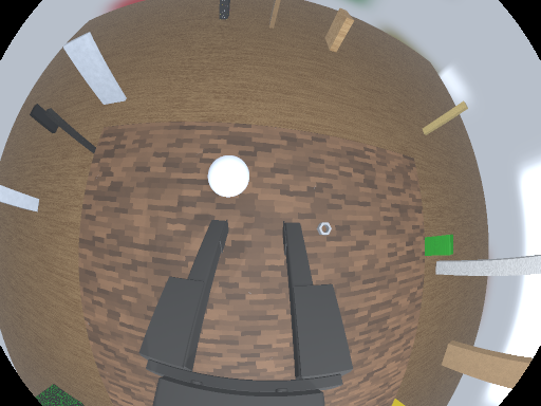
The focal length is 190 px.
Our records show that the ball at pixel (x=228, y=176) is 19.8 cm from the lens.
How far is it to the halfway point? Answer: That comes to 9.9 cm.
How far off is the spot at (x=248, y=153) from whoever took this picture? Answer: The depth is 26 cm.
